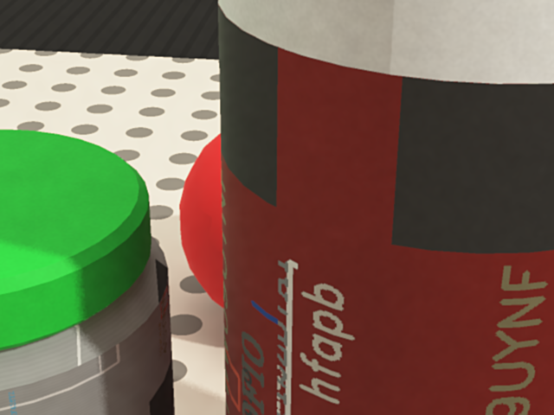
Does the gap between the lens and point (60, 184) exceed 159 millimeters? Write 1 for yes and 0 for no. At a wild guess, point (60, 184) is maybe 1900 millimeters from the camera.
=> 1
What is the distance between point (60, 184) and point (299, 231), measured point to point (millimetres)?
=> 69 millimeters
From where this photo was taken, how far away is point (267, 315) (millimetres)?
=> 187 millimeters
